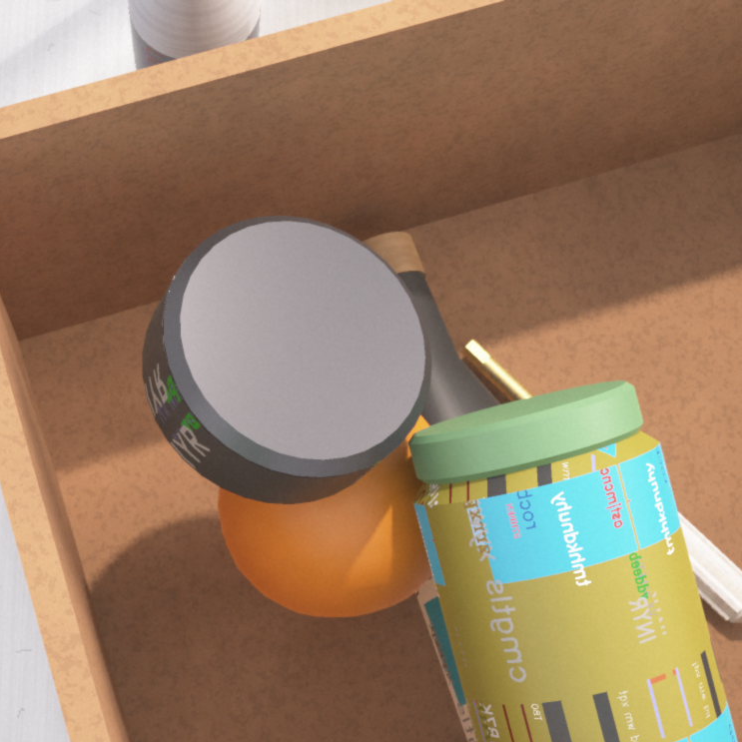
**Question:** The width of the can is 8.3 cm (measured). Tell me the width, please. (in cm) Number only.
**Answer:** 8.3

